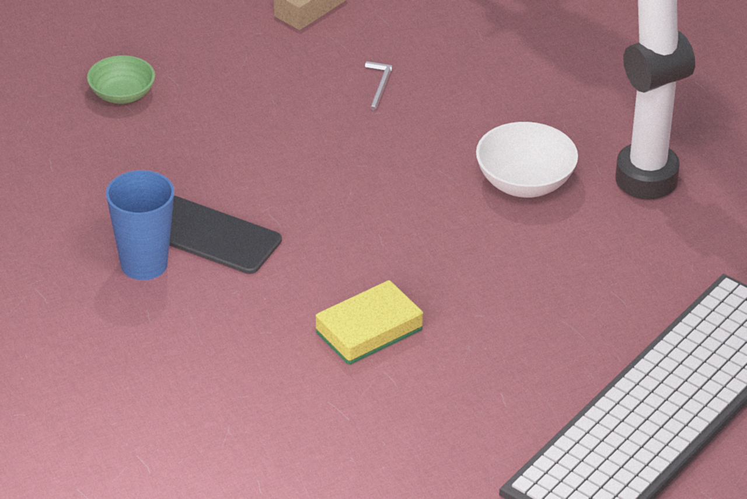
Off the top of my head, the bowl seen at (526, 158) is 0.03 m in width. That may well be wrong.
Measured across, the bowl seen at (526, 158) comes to 0.12 m.
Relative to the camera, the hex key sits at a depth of 3.28 m.
